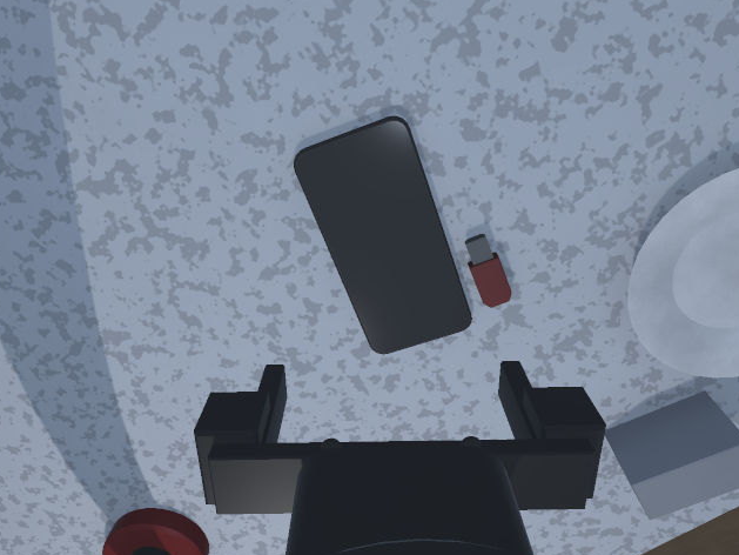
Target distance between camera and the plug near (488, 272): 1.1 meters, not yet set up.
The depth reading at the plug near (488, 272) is 0.38 meters.
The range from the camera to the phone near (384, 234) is 0.372 meters.
